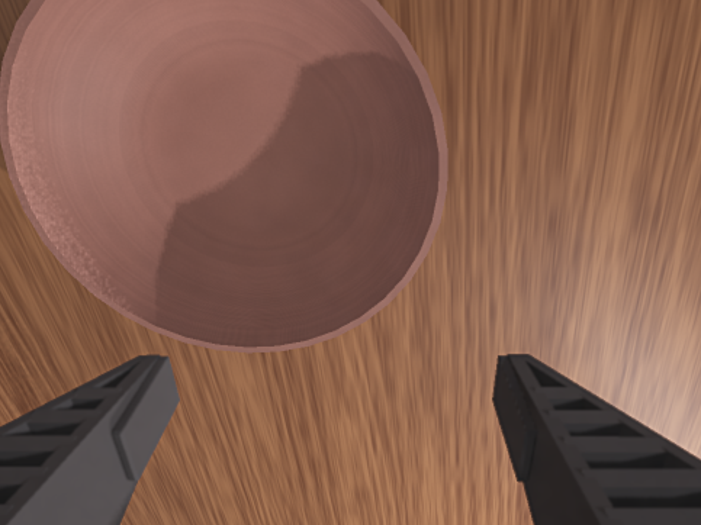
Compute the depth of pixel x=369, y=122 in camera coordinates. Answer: 17 cm
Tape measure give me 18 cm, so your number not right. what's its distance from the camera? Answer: 18 cm
